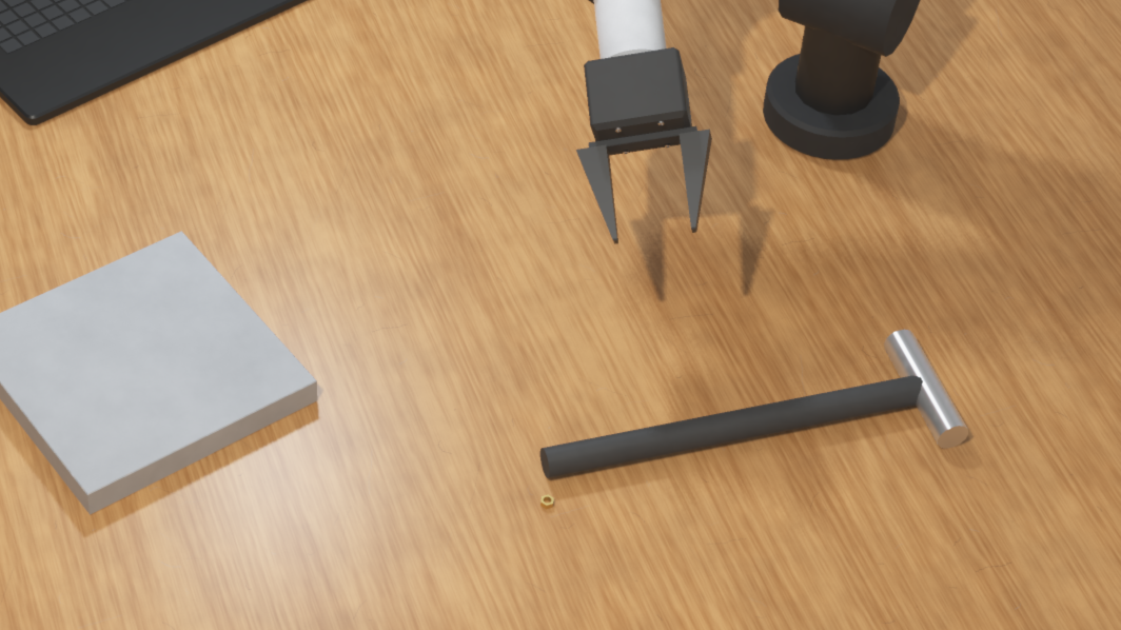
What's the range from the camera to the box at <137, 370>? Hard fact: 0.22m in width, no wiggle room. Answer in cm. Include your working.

Physical size = 22.0 cm (given)
Edge pixels: (20, 425), (251, 309)
Size in pixels = √((251 − 20)² + (425 − 309)²) = 258 px
Focal length ≈ 2400 px
Depth = focal length × physical size / size in pixels = 2400 × 22.0 / 258 = 204.7 cm
